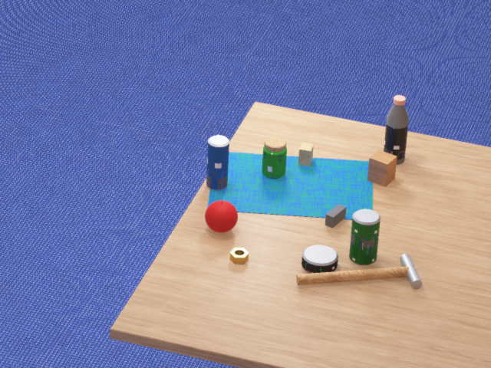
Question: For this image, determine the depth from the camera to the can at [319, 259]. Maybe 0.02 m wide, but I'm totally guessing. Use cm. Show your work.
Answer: Real size ≈ 8.5 cm
Edge pixels: (301, 259), (337, 259)
Apparent size = 337 − 301 = 36 px
Focal length ≈ 2050 px
Distance = focal length × real size ÷ apparent size = 2050 × 8.5 ÷ 36 = 484.0 cm
